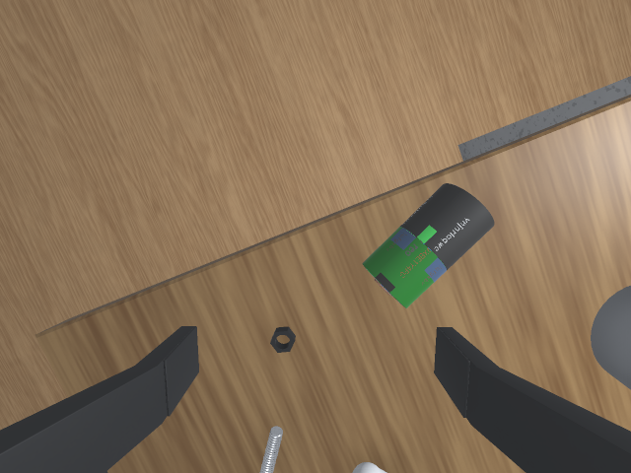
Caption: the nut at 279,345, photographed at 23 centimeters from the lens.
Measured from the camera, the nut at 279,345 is 23 centimeters away.
